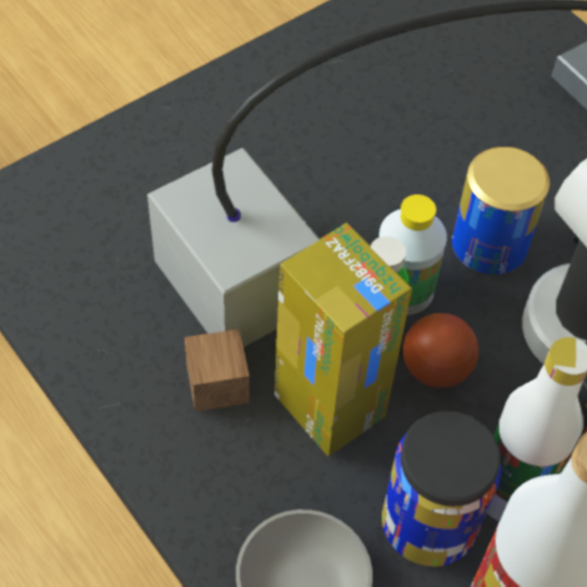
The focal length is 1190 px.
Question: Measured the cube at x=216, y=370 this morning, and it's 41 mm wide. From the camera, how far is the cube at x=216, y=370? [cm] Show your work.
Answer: Physical size: about 4.1 cm, as given
Edge pixels: (188, 374), (246, 365)
Size in the image = sqrt((246 - 188)^2 + (374 - 365)^2) = 59 px
Depth = focal length * physical size / size in the image = 1190 * 4.1 / 59 = 82.7 cm
